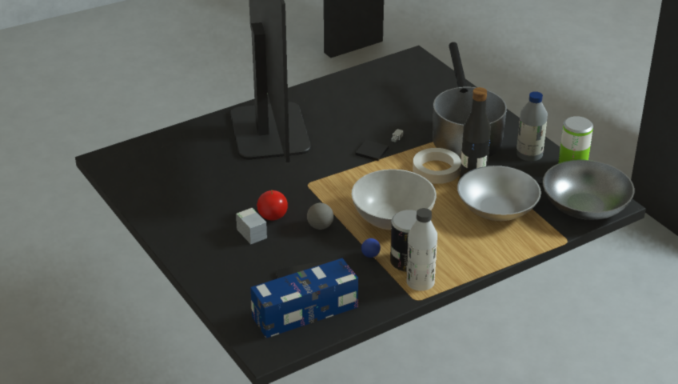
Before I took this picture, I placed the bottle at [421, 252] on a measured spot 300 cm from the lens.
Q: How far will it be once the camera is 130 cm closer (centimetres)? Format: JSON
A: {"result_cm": 170}
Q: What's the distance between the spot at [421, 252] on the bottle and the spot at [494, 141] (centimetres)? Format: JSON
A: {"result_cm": 65}
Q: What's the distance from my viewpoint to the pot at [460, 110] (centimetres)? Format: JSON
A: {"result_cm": 367}
